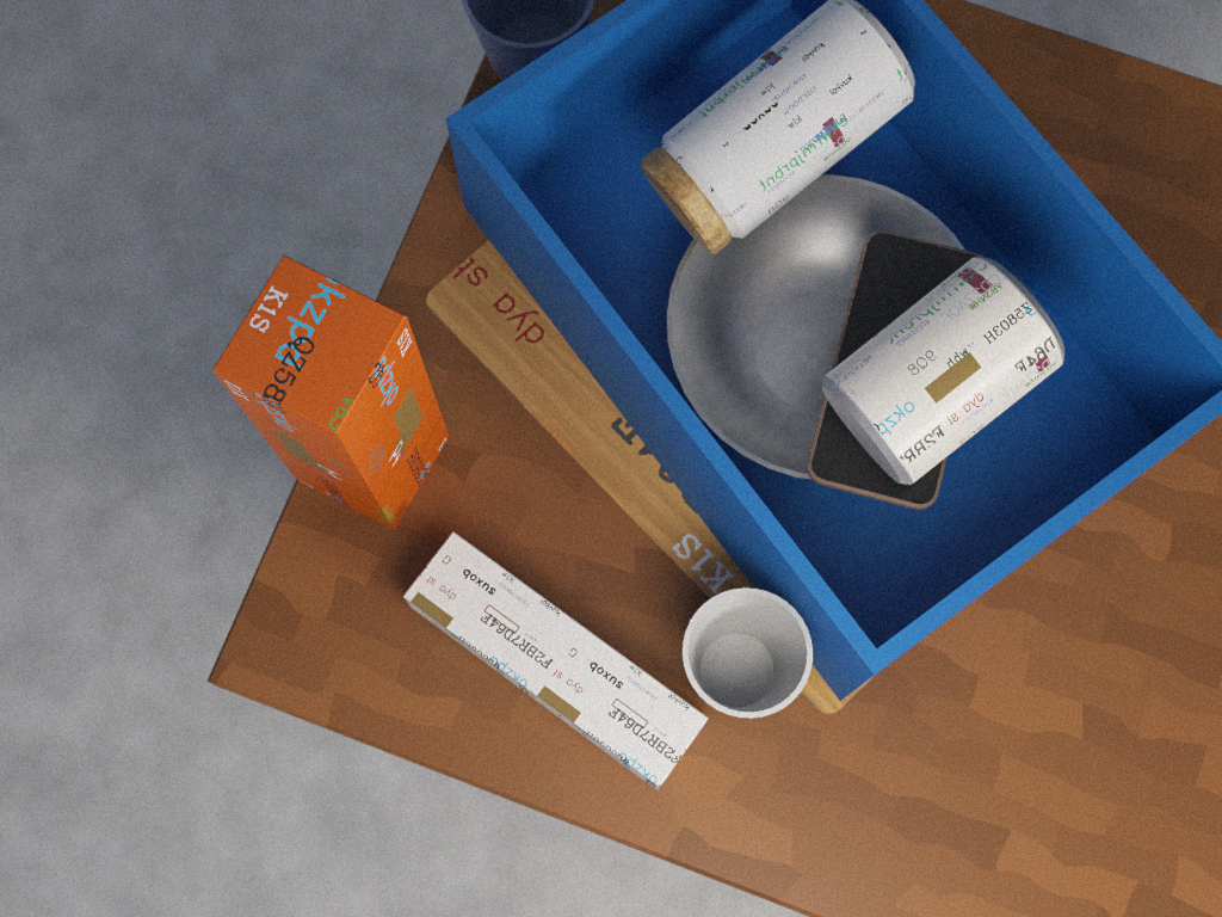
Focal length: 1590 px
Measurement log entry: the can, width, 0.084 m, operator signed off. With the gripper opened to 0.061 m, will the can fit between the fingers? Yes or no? No
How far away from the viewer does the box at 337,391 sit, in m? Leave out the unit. 0.868
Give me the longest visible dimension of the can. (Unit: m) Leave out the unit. 0.135
